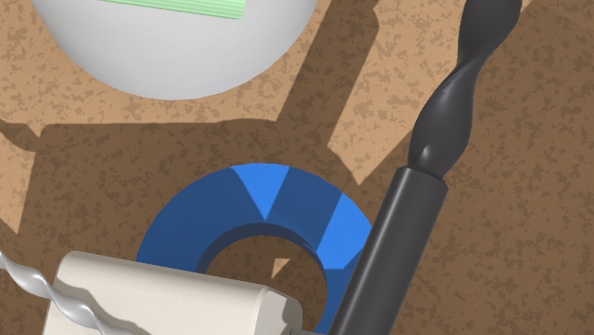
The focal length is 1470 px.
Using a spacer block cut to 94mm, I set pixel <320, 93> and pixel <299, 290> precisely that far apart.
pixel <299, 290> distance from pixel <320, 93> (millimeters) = 94
